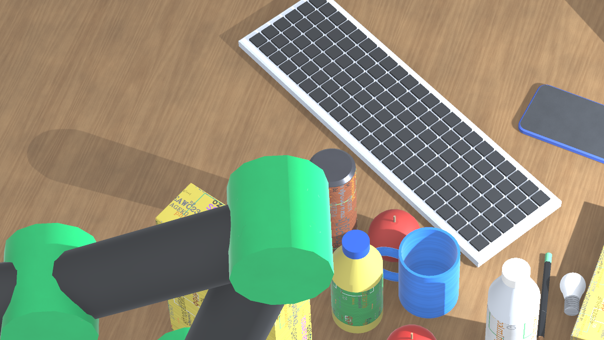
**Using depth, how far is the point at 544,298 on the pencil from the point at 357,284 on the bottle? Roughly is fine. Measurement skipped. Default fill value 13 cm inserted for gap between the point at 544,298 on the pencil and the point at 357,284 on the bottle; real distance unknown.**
23 cm.

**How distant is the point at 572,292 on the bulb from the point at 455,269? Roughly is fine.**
14 cm.

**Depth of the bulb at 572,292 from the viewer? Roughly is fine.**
247 cm.

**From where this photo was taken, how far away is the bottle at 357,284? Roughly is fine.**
239 cm.

